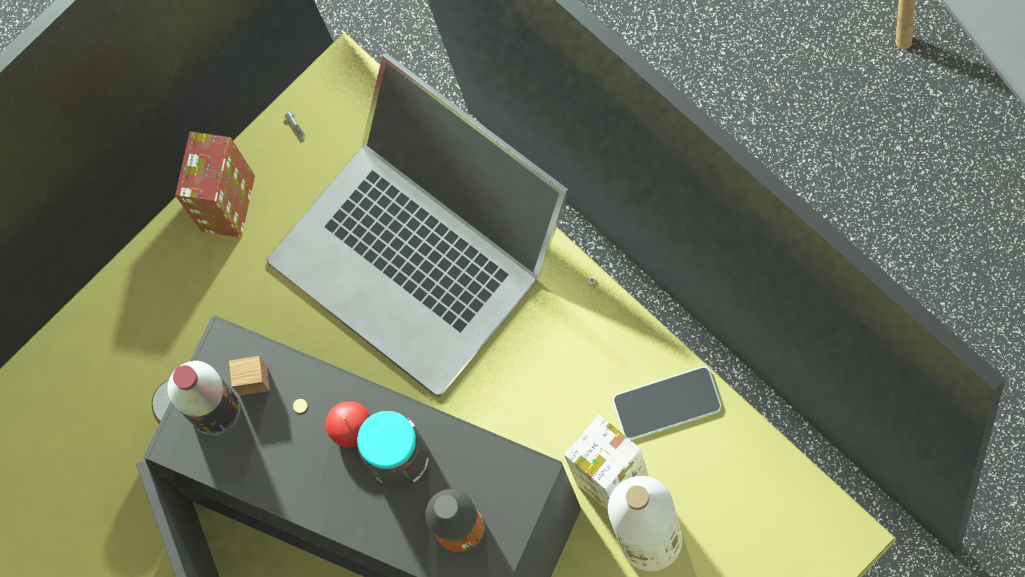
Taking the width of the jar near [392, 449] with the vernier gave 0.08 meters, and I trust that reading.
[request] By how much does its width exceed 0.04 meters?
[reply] 0.04 meters
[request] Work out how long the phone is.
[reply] about 0.15 meters
